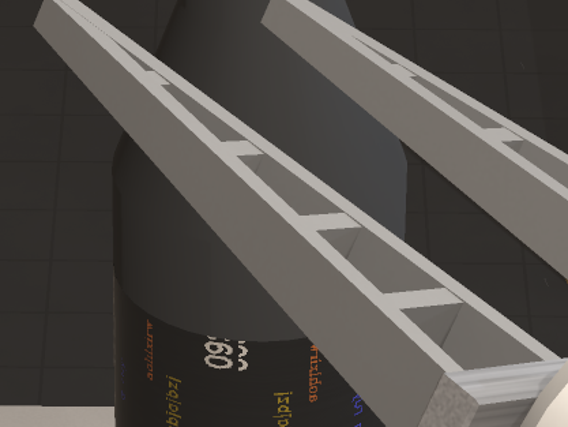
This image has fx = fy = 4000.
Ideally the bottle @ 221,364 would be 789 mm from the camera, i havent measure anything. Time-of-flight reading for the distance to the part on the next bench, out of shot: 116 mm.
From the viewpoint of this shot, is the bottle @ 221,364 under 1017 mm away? Yes
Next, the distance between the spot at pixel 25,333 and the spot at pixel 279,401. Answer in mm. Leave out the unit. 1366
